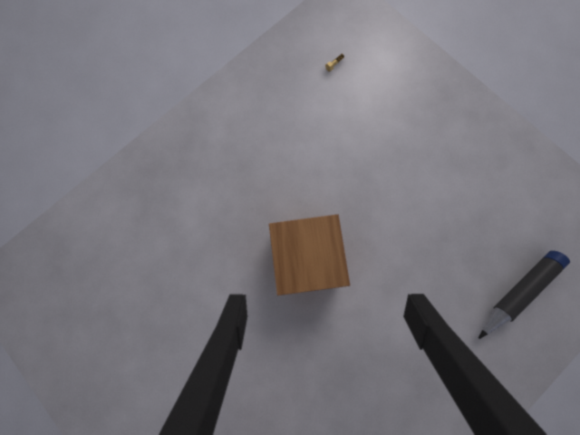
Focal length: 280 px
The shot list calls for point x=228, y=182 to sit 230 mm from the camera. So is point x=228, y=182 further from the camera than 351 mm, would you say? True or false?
false
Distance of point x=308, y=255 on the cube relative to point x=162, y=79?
237 mm
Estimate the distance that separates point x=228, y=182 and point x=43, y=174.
182 mm
